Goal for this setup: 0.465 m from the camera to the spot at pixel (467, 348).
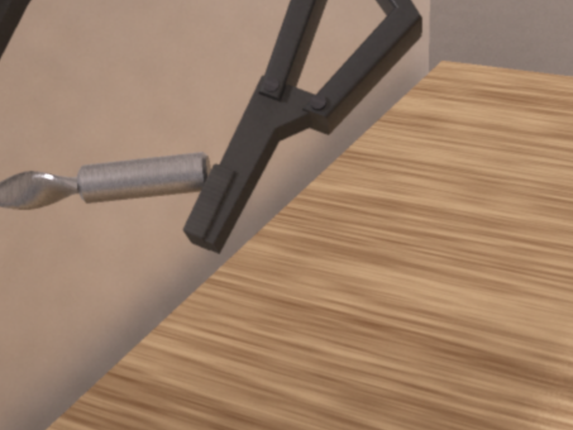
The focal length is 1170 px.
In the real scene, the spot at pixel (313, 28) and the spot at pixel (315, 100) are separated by 0.03 m, point to point.
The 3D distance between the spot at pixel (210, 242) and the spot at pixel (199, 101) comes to 0.266 m.
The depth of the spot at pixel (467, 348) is 0.542 m.
